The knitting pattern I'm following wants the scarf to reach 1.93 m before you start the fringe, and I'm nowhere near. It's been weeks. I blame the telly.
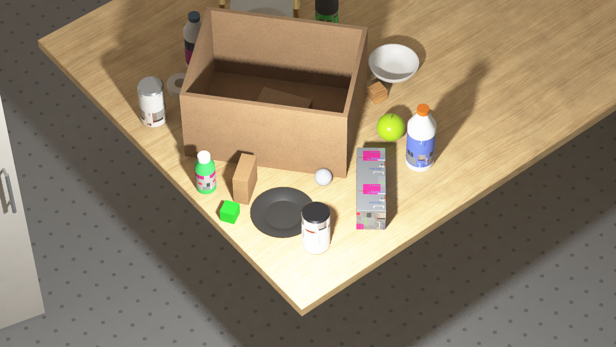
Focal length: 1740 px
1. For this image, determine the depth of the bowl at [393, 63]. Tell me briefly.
4.44 m.
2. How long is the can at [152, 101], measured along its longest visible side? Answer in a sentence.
I'd say 0.13 m.
